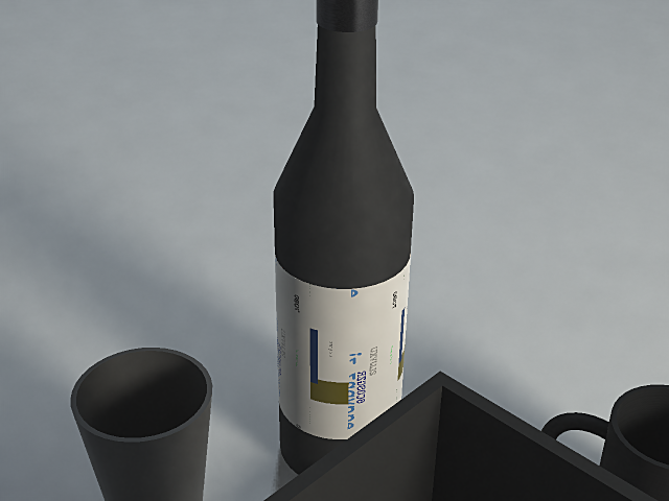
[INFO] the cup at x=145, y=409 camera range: 600 mm.
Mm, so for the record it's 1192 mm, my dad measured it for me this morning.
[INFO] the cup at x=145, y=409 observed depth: 1192 mm.
